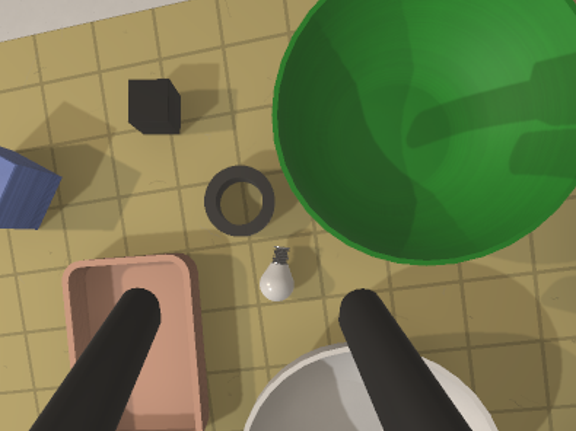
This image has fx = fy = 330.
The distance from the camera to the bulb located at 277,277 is 21.5 centimetres.
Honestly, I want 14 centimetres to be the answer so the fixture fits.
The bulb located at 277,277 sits 21.5 centimetres from the camera.
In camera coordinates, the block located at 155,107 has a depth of 21.4 centimetres.
